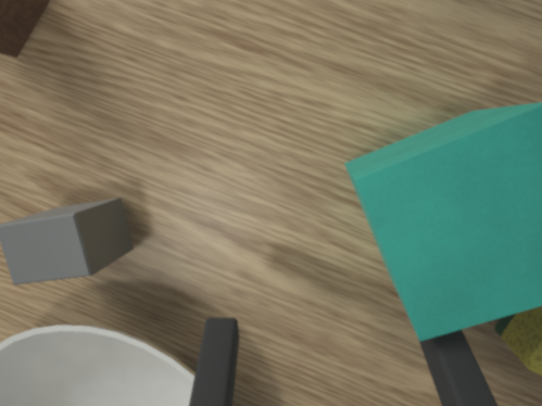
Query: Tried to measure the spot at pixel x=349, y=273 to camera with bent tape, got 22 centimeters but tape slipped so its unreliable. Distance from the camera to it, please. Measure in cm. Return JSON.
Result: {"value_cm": 18.2}
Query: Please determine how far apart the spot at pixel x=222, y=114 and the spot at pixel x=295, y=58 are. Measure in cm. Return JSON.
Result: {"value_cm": 4.3}
